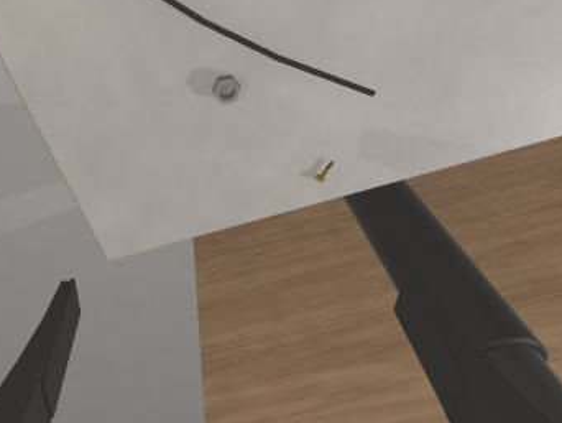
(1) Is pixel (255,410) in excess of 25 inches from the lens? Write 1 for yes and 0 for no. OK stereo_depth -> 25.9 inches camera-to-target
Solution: 1
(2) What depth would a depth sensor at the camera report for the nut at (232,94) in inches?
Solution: 13.3
